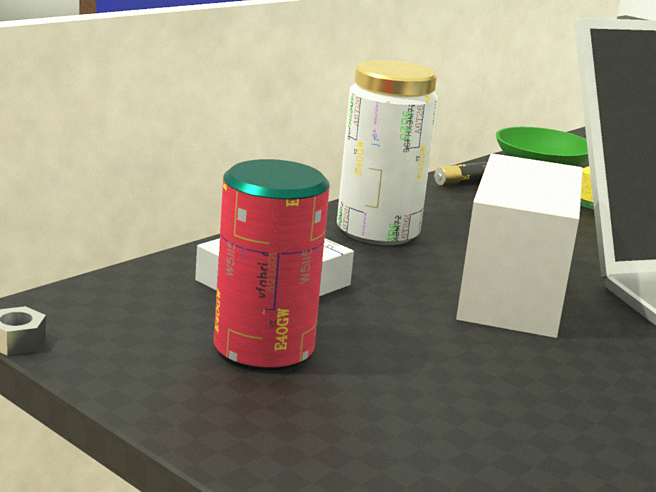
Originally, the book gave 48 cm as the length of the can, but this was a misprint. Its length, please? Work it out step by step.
Depth ≈ 68.5 cm
Endpoints: (261, 369), (278, 160)
Span in the image = sqrt((278 - 261)^2 + (369 - 160)^2) = 210 px
Focal length ≈ 1090 px
Real span = depth * span in the image / focal length = 68.5 * 210 / 1090 = 13.2 cm
